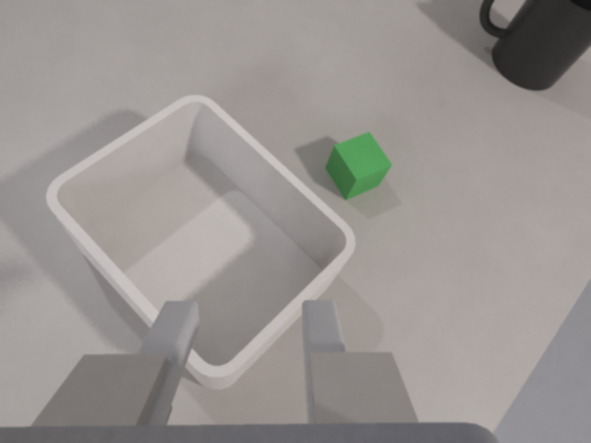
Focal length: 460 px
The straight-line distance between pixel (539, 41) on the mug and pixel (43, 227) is 0.461 meters.
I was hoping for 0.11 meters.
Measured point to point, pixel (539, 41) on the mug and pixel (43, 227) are 0.461 meters apart.
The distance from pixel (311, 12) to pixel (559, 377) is 0.96 meters.
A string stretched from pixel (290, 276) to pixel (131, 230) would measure 0.125 meters.
